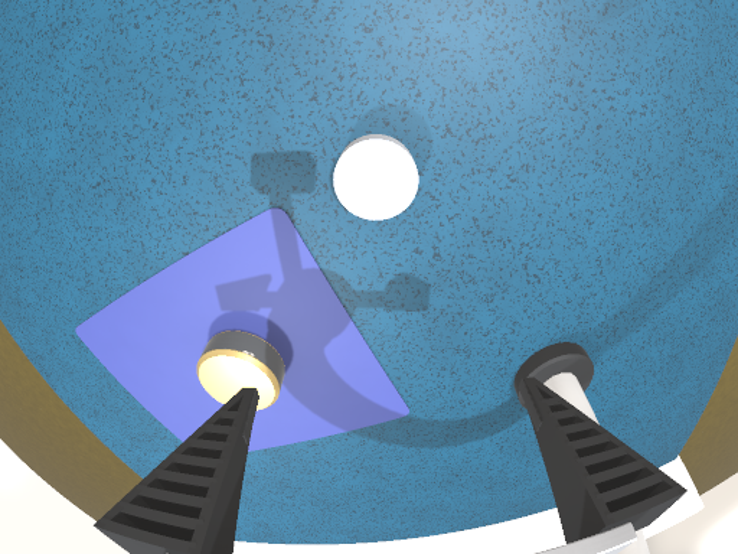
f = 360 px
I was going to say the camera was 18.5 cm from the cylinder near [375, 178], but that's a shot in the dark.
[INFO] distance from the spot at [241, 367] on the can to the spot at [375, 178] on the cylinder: 20.2 cm
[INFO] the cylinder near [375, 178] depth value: 23.1 cm
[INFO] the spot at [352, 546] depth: 63.1 cm
